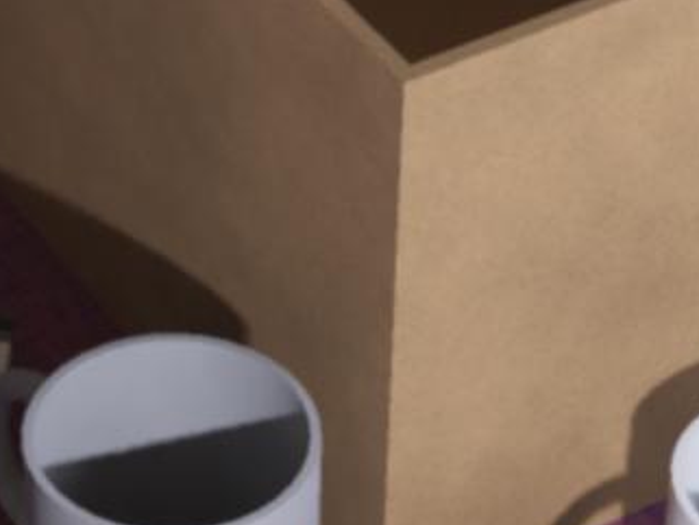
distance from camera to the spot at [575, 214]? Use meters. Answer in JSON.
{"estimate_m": 1.26}
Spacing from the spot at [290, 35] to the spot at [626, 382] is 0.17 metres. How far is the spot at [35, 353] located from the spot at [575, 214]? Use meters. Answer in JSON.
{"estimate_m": 0.24}
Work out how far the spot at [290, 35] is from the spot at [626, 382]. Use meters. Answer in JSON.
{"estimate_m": 0.17}
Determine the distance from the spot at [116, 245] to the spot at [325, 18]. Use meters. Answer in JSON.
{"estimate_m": 0.21}
